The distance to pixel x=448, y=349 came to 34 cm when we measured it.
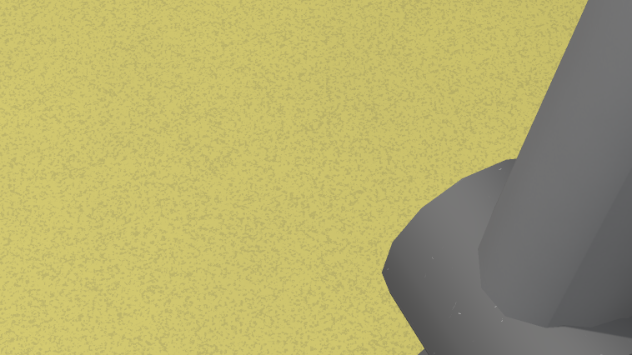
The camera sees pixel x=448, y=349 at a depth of 34 cm.
